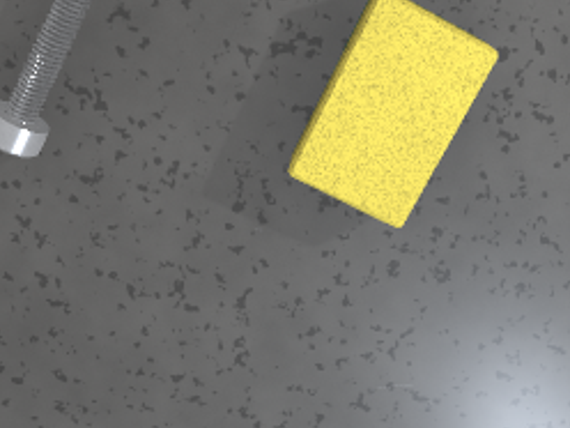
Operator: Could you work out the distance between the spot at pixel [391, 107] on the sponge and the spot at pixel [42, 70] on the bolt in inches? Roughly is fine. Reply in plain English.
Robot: Straight-line distance, the spot at pixel [391, 107] on the sponge to the spot at pixel [42, 70] on the bolt: 7in.
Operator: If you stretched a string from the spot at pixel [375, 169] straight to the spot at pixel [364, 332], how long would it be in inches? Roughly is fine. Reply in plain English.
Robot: From the spot at pixel [375, 169] to the spot at pixel [364, 332] it is 4in.
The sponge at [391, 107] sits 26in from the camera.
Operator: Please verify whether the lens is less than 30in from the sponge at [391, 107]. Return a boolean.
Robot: True
